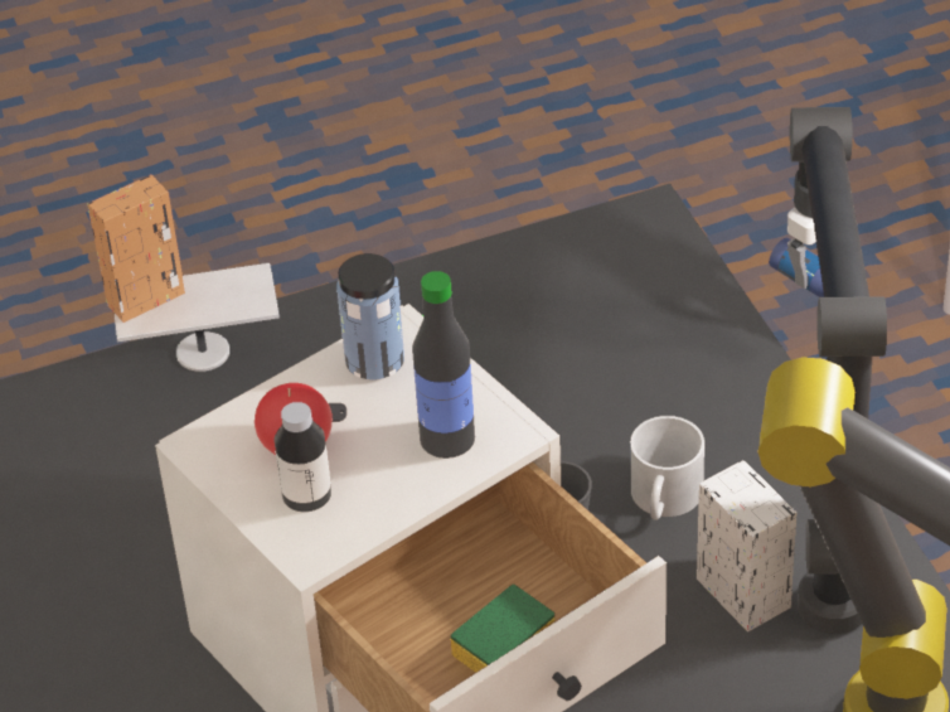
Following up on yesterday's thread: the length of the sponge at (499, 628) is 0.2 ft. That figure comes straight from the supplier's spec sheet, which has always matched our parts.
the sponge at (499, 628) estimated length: 0.2 ft
